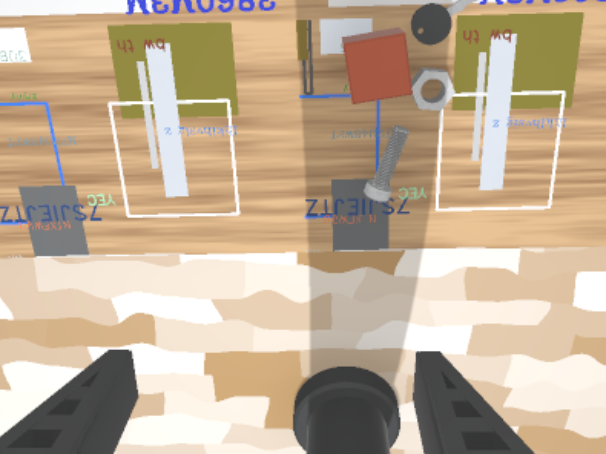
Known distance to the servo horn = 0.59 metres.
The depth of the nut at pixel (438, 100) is 0.35 metres.
